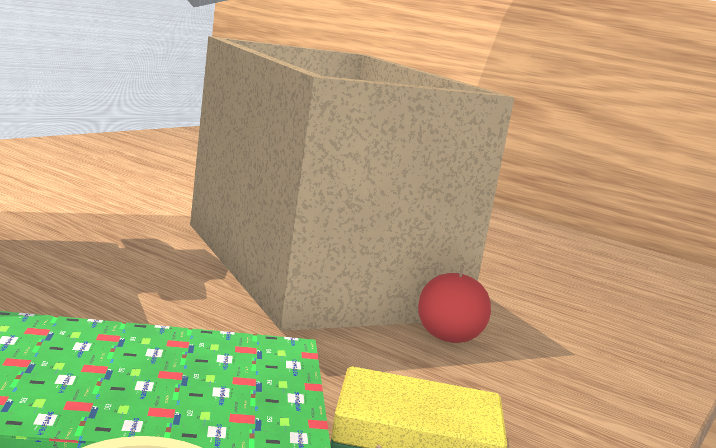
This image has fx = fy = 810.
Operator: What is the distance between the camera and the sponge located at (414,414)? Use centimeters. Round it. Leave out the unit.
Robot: 54
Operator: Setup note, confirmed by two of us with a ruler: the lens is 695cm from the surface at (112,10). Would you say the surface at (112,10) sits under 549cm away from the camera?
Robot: No.
